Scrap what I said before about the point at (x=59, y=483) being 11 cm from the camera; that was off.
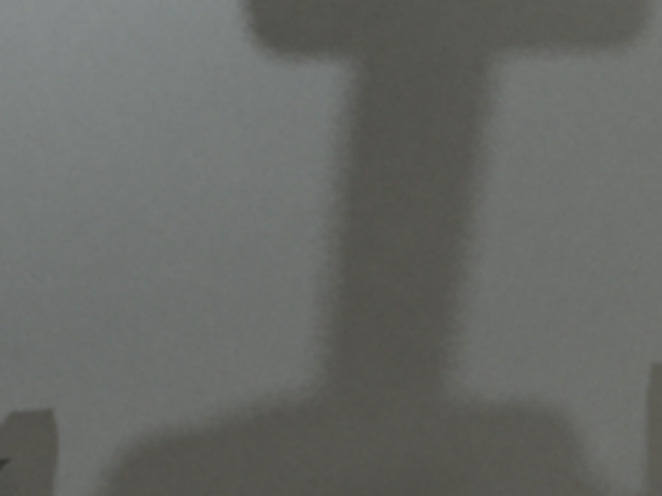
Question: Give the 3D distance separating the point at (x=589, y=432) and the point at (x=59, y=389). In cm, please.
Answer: 6.7 cm

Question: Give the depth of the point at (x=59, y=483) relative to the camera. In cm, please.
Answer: 12.2 cm

